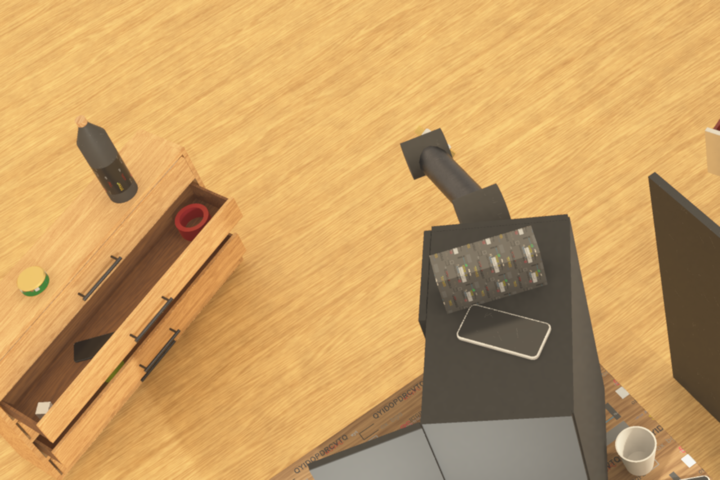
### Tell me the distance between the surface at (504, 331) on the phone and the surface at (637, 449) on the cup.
0.63 m

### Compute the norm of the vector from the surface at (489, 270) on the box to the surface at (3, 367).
1.81 m

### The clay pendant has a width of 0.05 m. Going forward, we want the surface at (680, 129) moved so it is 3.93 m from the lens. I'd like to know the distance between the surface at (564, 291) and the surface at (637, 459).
0.6 m

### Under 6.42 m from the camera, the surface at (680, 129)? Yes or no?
Yes

